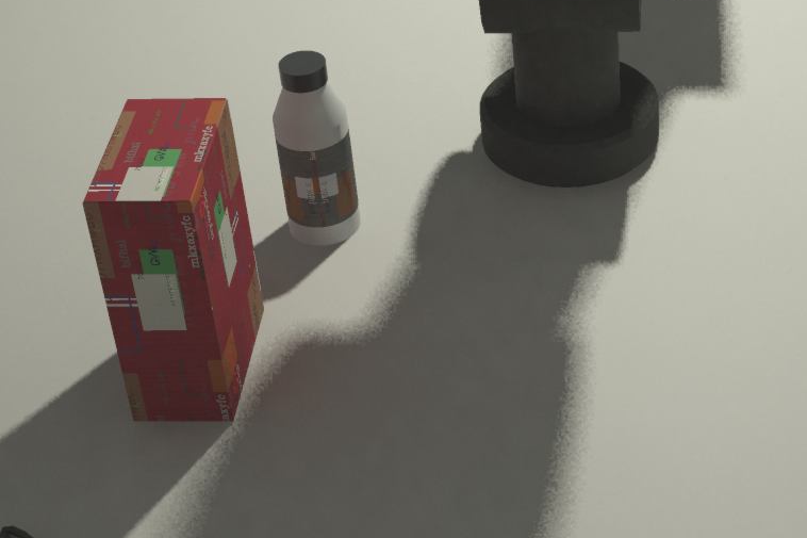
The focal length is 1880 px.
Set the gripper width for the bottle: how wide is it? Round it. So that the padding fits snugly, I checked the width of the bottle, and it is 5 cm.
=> 5 cm
